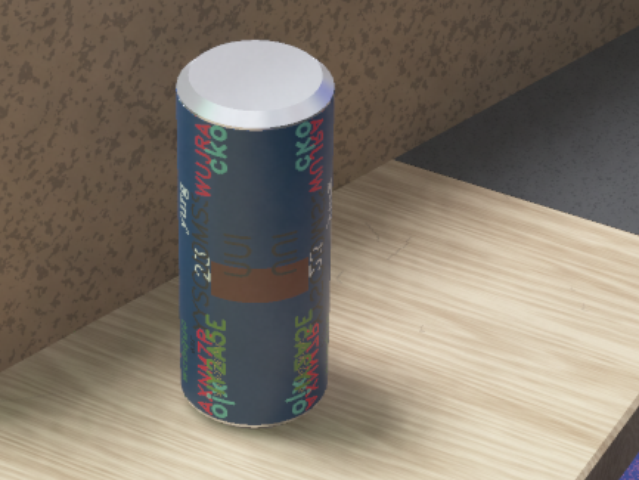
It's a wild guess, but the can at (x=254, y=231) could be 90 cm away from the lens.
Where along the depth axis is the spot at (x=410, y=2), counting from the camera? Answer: approximately 108.7 cm
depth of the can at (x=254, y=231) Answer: approximately 92.7 cm
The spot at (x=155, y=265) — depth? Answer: approximately 104.3 cm
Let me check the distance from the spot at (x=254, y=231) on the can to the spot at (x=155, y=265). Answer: approximately 12.4 cm
